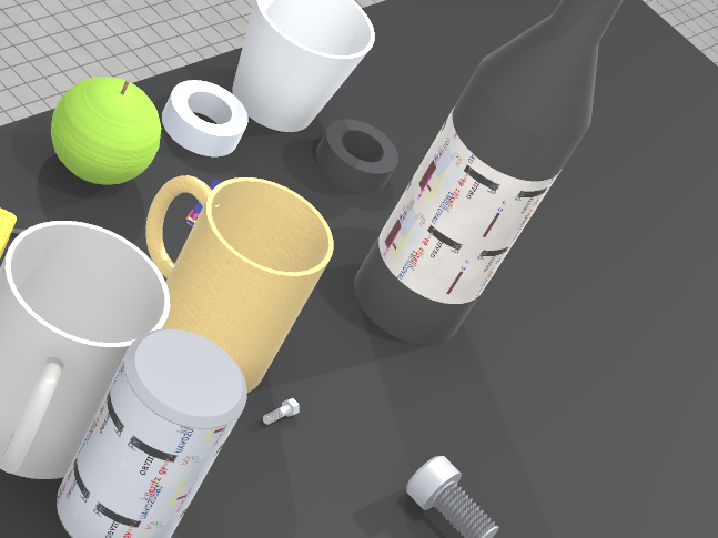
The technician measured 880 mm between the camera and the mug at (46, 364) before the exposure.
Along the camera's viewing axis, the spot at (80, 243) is 939 mm out.
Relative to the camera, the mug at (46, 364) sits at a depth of 880 mm.
